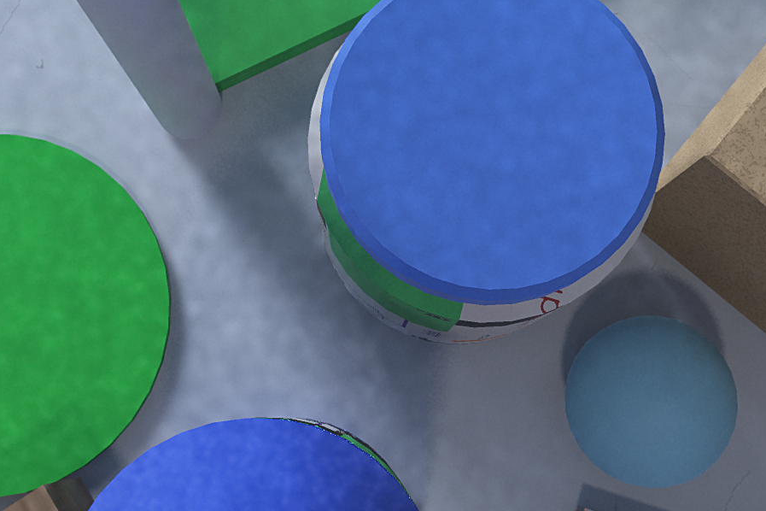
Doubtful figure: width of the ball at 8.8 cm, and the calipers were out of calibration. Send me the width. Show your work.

Distance ≈ 34.6 cm
Edge pixels: (575, 439), (726, 364)
Span in the image = √((726 - 575)² + (439 - 364)²) = 169 px
Focal length ≈ 1400 px
True span = distance · span in the image / focal length = 34.6 · 169 / 1400 = 4.2 cm
